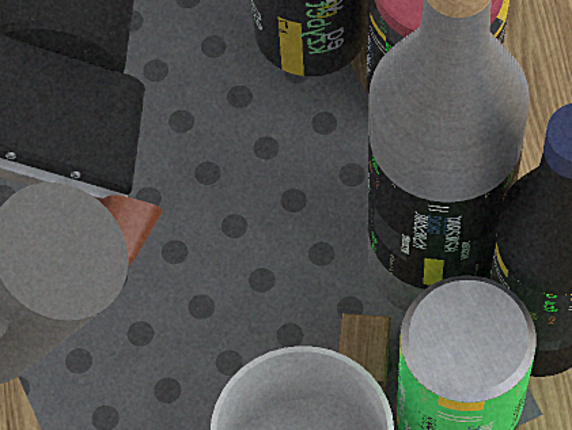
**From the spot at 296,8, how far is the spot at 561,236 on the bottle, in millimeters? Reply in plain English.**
That's roughly 232 mm.

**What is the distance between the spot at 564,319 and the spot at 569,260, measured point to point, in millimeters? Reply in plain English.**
My estimate is 66 mm.

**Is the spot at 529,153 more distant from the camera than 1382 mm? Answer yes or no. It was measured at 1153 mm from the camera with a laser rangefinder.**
No

